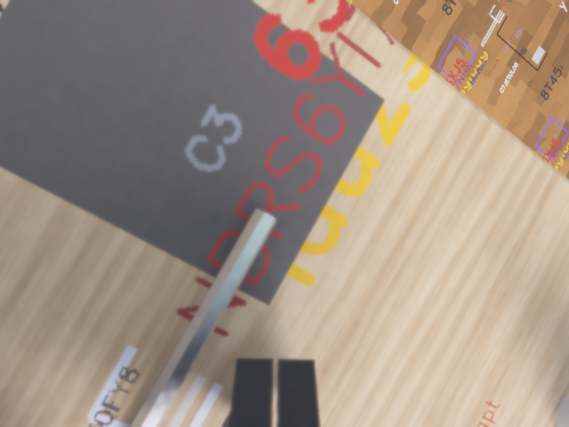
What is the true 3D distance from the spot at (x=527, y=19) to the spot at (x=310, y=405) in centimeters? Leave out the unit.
121.6
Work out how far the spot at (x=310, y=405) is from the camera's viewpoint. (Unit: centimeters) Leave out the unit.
9.6
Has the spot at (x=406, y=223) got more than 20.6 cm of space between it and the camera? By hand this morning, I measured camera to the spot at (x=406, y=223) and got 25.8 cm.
yes
